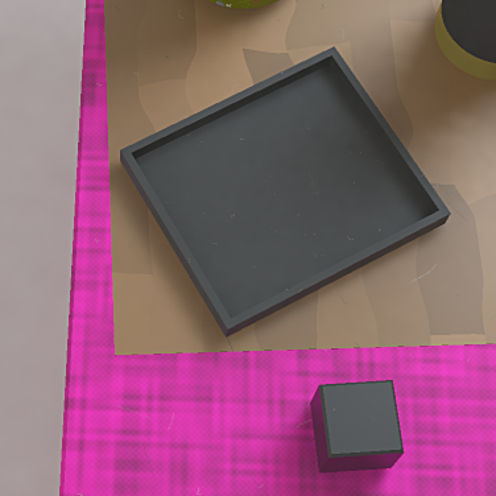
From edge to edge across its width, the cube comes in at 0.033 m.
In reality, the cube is 0.033 m wide.
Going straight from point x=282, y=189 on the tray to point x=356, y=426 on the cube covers 0.117 m.
